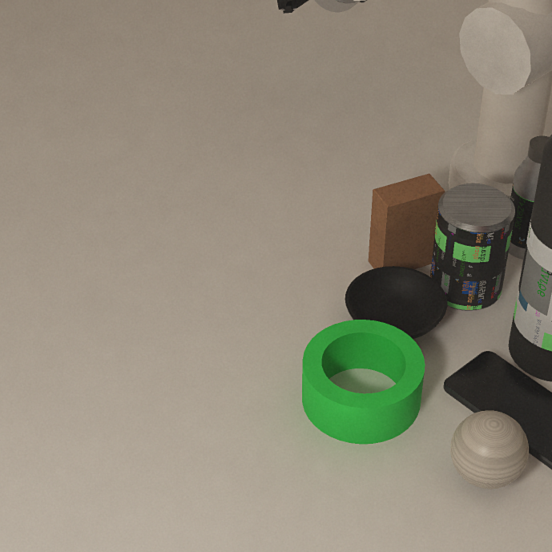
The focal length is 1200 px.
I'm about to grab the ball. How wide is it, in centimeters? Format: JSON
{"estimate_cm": 6.4}
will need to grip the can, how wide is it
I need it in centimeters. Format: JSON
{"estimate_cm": 7.1}
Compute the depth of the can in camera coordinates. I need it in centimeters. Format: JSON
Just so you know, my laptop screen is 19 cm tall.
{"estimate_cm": 114.2}
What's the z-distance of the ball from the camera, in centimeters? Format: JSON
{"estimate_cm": 99.8}
